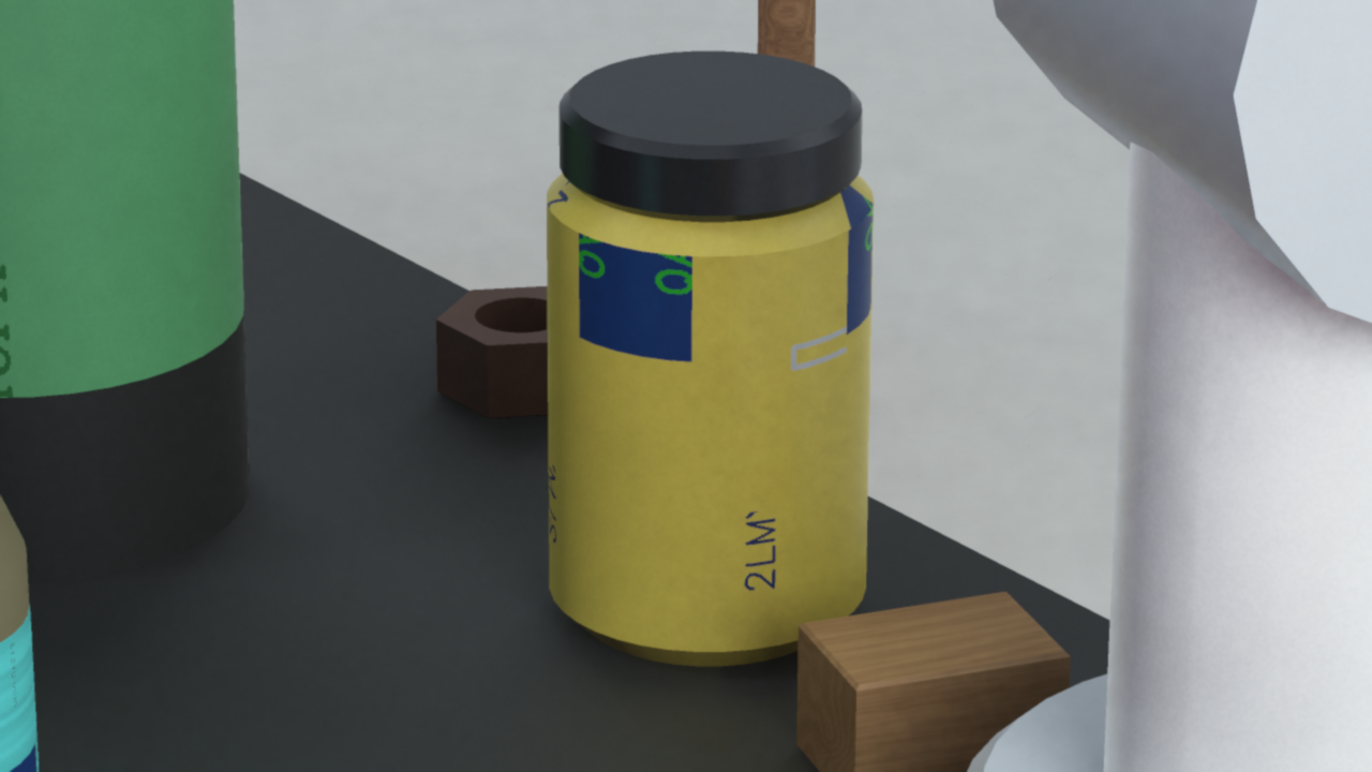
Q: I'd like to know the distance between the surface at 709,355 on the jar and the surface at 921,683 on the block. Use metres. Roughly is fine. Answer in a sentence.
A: The distance from the surface at 709,355 on the jar to the surface at 921,683 on the block is 0.08 metres.
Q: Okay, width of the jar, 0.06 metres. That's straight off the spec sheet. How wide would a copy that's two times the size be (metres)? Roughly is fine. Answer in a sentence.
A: It works out to 0.12 metres.
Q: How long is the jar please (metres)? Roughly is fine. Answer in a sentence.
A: Along its longest axis, the jar measures 0.12 metres.
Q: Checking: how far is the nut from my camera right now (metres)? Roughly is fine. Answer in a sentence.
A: The depth of the nut is 1.02 metres.
